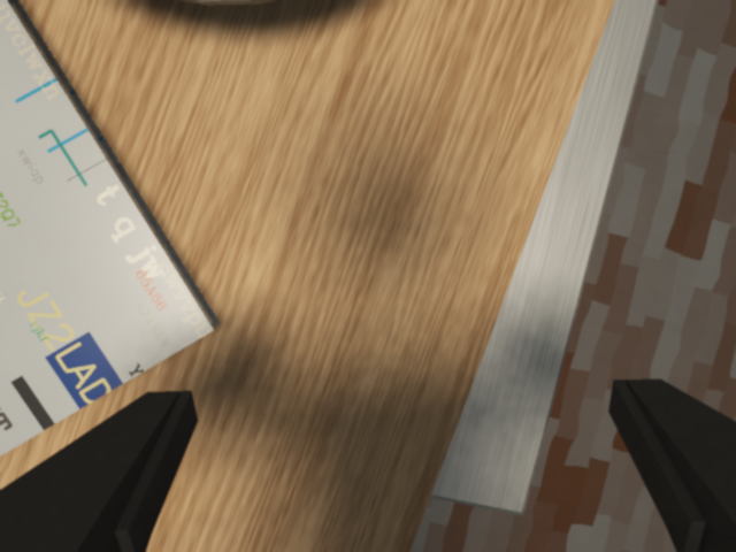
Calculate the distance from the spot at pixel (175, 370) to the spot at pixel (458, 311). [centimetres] 10.5
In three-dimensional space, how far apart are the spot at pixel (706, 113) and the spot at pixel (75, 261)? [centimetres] 99.5
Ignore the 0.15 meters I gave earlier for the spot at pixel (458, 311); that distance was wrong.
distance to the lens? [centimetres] 22.9
